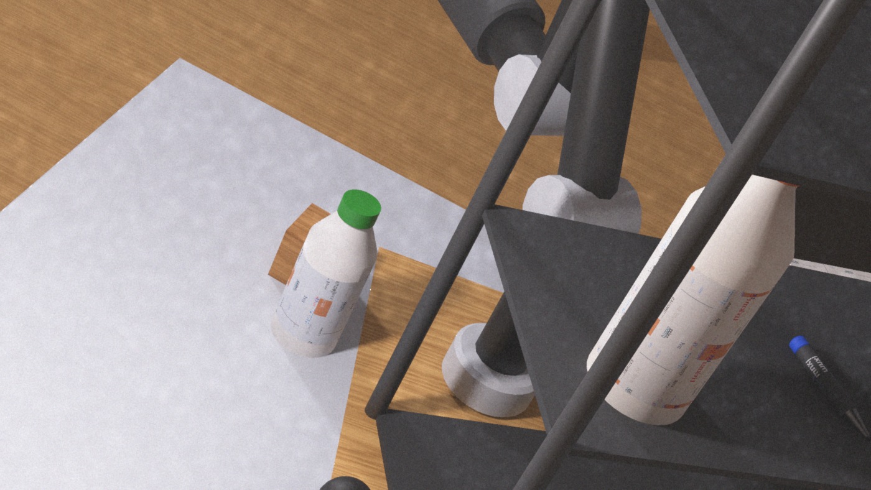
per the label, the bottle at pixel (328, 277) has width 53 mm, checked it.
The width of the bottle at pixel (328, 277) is 53 mm.
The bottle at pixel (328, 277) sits 1023 mm from the camera.
